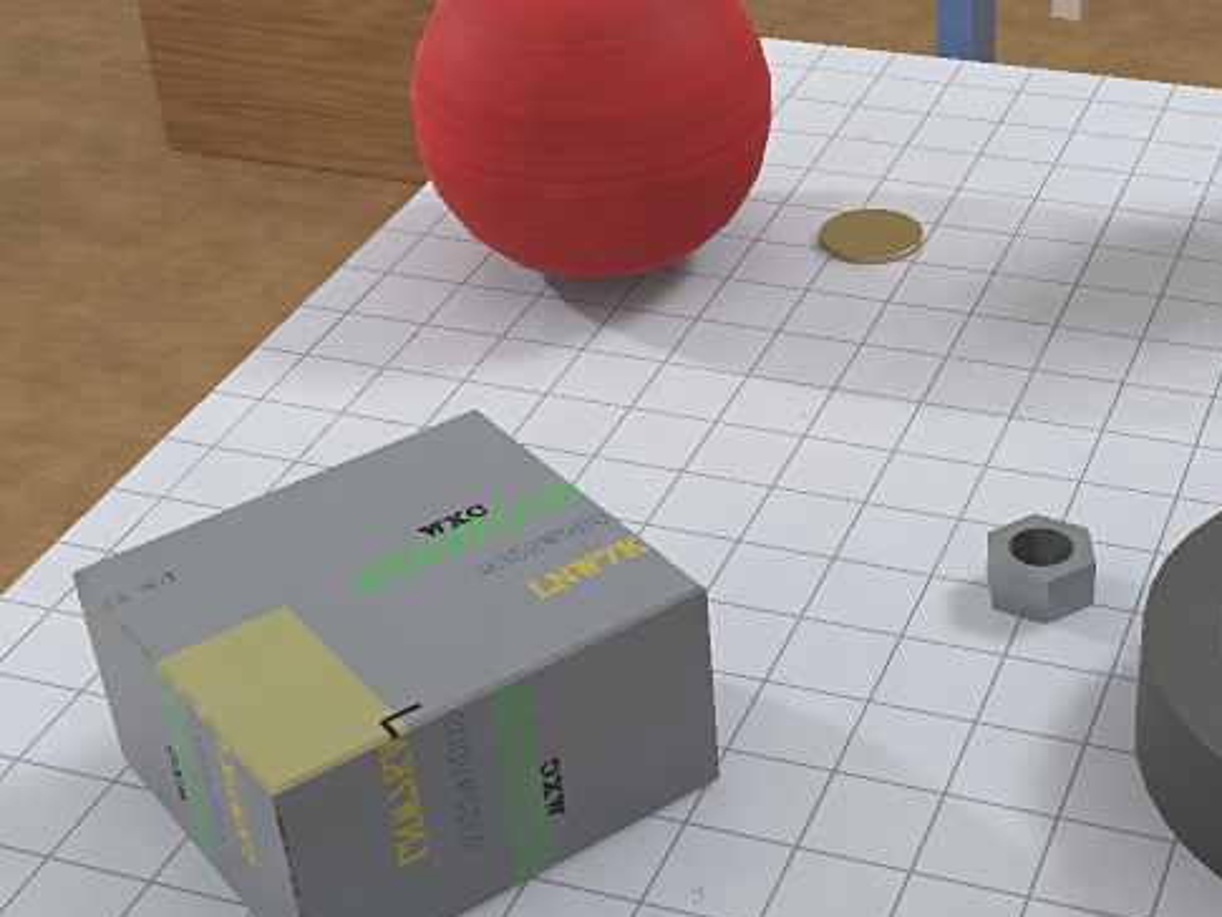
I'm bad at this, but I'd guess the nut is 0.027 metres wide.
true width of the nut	0.02 metres
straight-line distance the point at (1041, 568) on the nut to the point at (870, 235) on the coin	0.151 metres
